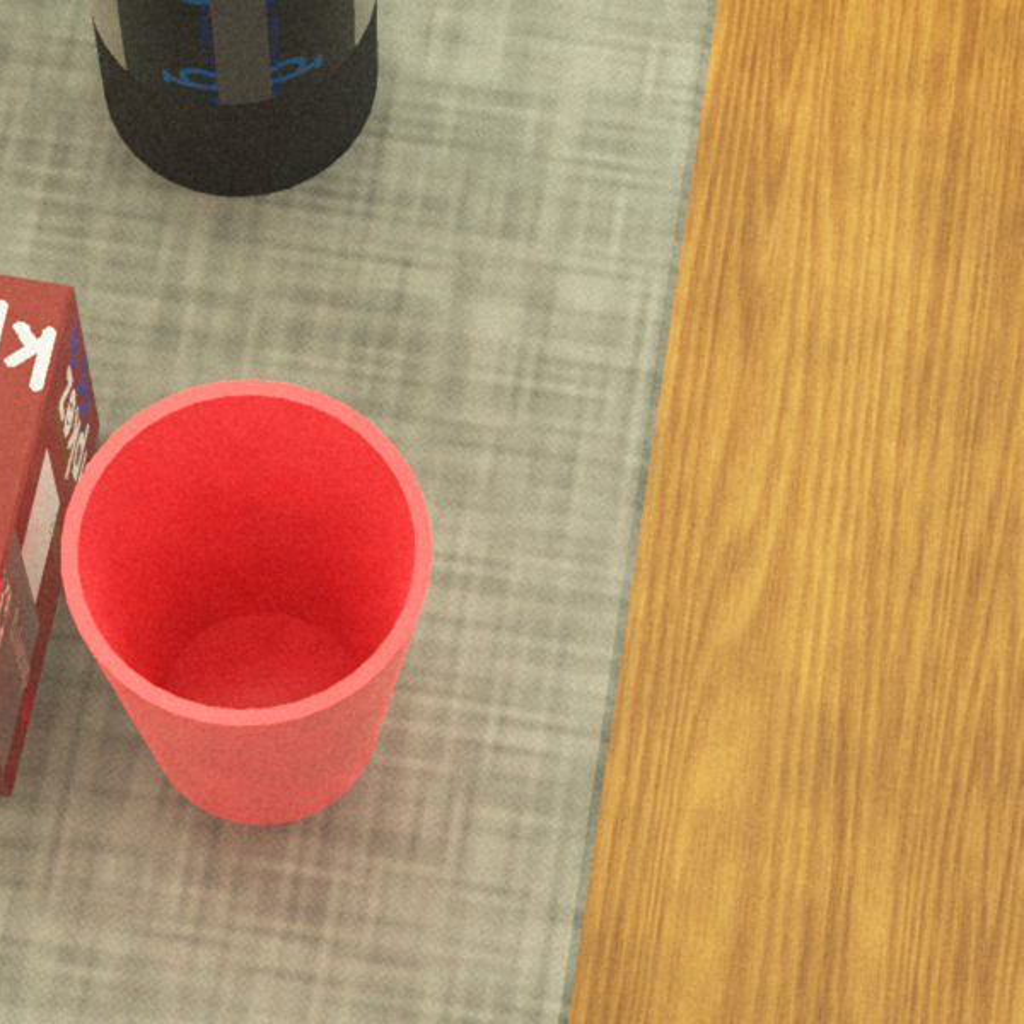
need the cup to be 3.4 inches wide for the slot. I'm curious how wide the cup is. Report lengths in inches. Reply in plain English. Approximately 2.6 inches.
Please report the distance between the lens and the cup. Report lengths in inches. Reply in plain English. Around 30 inches.
